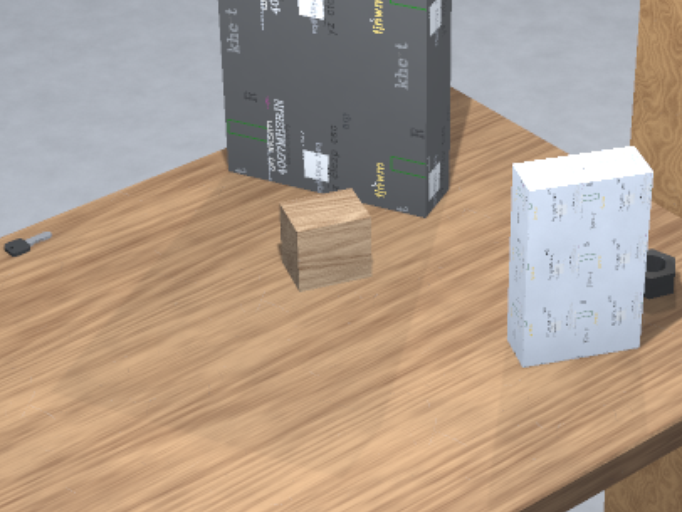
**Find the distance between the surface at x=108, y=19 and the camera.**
393 cm.

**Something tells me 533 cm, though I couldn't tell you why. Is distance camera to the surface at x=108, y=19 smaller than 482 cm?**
Yes.

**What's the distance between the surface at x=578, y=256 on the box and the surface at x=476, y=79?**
225 cm.

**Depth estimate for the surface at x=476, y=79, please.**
369 cm.

